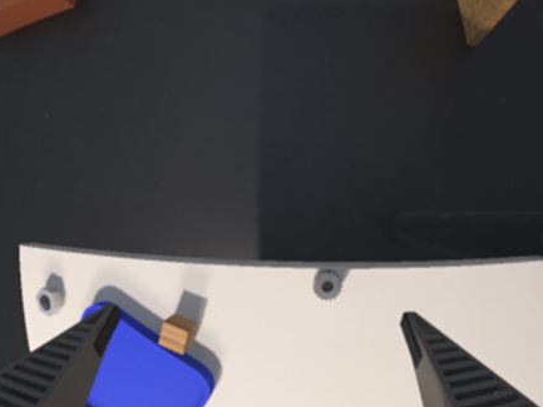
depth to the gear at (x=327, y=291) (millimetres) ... 290
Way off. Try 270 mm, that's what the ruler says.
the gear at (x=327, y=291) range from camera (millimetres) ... 270
